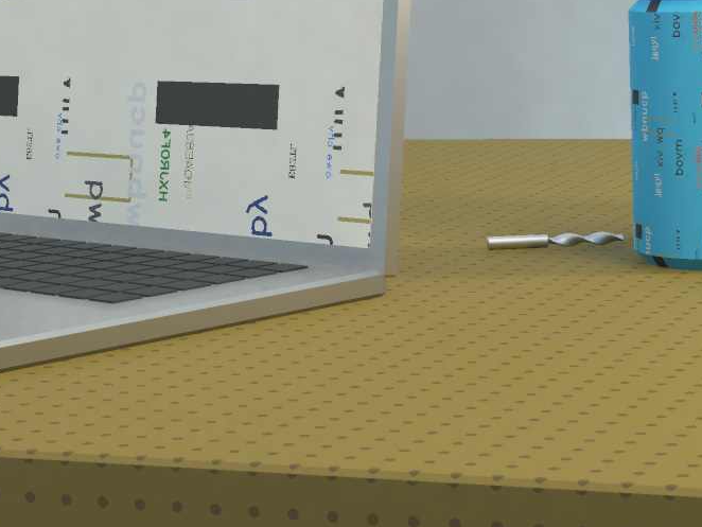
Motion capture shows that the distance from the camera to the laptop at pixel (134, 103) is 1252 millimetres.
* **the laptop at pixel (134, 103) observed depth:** 1252 millimetres
